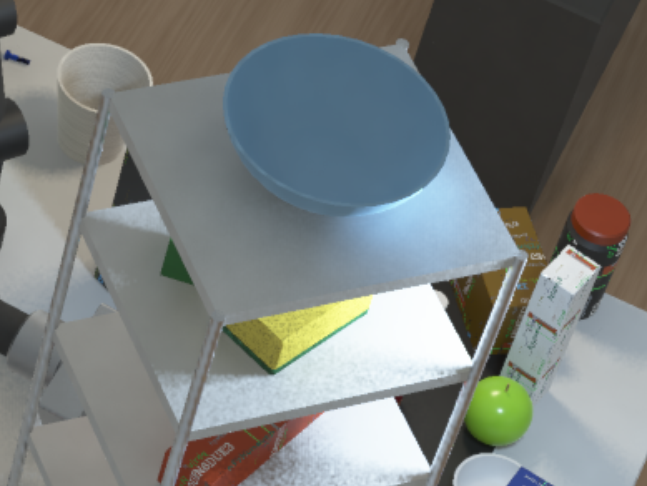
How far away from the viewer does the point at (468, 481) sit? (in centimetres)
315
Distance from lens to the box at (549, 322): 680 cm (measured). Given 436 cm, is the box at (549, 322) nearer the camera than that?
No
